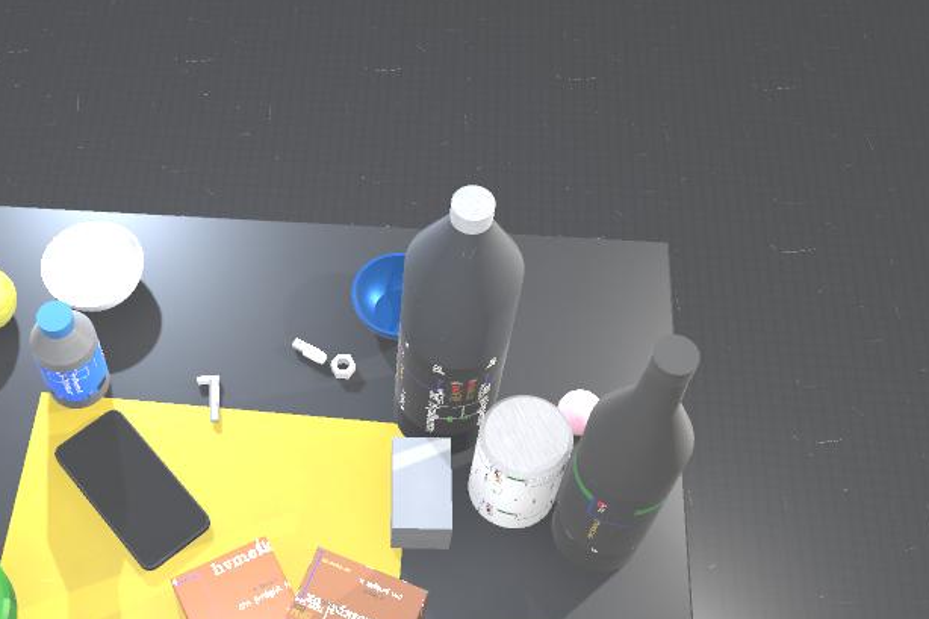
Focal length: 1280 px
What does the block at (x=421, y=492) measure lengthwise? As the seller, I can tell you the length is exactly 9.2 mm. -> 9.2 mm can't be right. It looks like about 9.2 centimeters.
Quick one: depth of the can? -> 100 centimeters
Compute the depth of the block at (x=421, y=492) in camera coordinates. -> 105.8 centimeters
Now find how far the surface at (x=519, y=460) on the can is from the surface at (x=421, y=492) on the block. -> 9.7 centimeters
